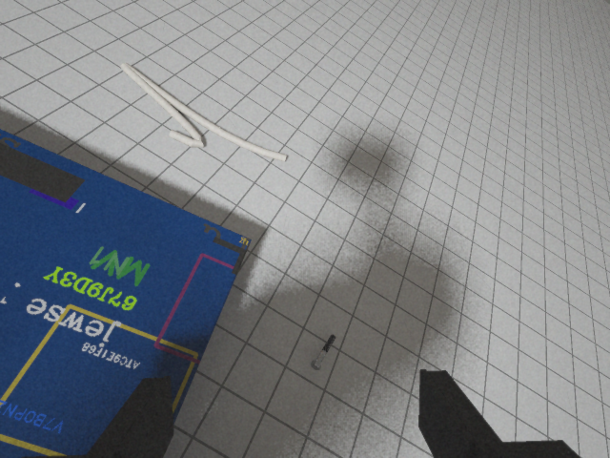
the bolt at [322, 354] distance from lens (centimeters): 18.6
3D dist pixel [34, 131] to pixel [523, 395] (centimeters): 30.8
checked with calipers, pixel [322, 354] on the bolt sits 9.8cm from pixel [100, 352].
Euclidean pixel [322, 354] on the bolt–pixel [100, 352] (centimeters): 9.8
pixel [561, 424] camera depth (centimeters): 22.3
